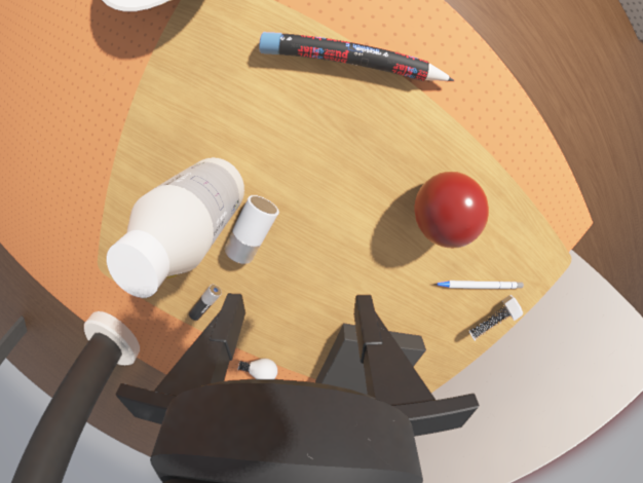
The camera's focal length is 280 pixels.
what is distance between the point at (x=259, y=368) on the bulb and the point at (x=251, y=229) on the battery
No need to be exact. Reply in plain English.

Taking depth into account, the point at (x=259, y=368) on the bulb and the point at (x=251, y=229) on the battery are 7 in apart.

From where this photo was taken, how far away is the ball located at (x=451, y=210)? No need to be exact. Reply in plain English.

Seen from the camera, the ball located at (x=451, y=210) lies at a depth of 7 in.

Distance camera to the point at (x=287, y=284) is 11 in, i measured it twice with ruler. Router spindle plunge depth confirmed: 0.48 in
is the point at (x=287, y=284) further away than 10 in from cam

yes

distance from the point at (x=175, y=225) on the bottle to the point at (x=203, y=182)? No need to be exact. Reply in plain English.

Going straight from the point at (x=175, y=225) on the bottle to the point at (x=203, y=182) covers 2 in.

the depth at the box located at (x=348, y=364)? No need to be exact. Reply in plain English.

Along the camera's viewing axis, the box located at (x=348, y=364) is 12 in out.

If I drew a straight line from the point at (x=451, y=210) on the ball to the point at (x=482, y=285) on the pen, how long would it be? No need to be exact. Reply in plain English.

Straight-line distance, the point at (x=451, y=210) on the ball to the point at (x=482, y=285) on the pen: 6 in.

